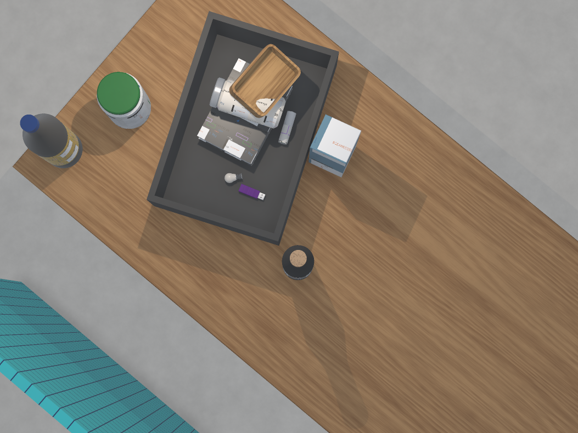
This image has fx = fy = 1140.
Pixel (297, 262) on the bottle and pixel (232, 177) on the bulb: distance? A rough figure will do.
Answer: approx. 0.3 m
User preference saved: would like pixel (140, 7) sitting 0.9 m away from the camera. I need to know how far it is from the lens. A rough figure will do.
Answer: approx. 3.2 m
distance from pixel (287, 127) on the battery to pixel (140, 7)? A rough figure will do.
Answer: approx. 1.1 m
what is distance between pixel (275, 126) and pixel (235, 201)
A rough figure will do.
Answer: approx. 0.2 m
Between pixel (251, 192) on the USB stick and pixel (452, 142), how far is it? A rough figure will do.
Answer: approx. 0.4 m
